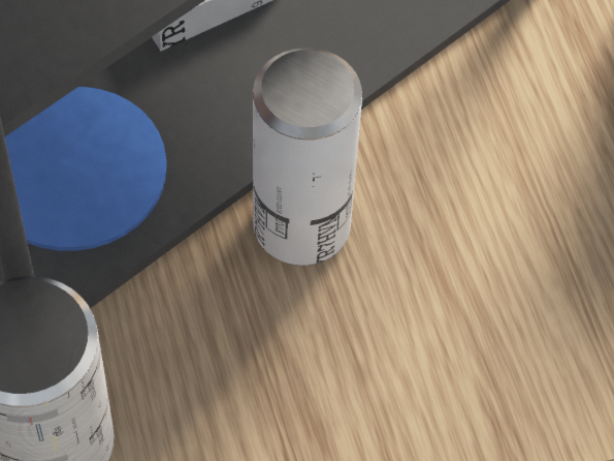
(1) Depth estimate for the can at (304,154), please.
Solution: 916 millimeters
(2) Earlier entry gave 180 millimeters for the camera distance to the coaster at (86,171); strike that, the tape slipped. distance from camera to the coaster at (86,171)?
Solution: 1030 millimeters
